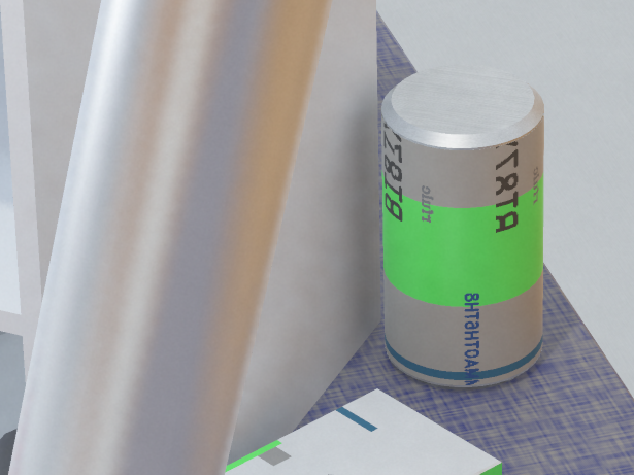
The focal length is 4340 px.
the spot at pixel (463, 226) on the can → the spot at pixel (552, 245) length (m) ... 1.45
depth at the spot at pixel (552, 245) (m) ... 3.2
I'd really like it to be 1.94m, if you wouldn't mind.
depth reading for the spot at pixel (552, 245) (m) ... 3.2
